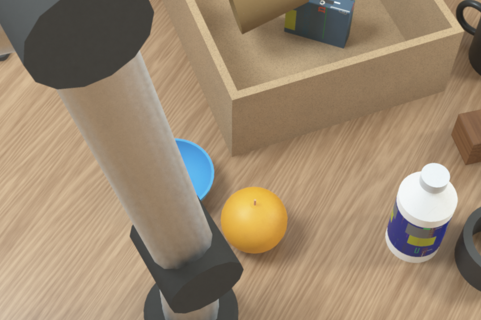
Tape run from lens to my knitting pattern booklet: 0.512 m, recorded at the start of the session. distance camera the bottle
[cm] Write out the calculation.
Actual span ≈ 6.2 cm
Endpoints: (395, 201), (449, 223)
Apparent span = √((449 - 395)² + (223 - 201)²) = 58 px
Focal length ≈ 890 px
Distance = focal length × actual span / apparent span = 890 × 6.2 / 58 = 95.1 cm
